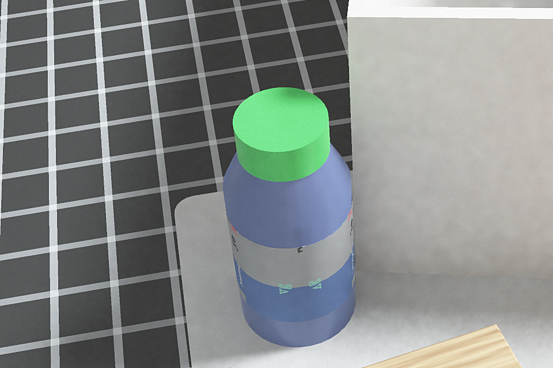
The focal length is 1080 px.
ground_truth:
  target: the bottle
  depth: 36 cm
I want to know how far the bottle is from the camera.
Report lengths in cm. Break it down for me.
Depth = 36.0 cm (from the question)
So the depth is 36.0 cm.
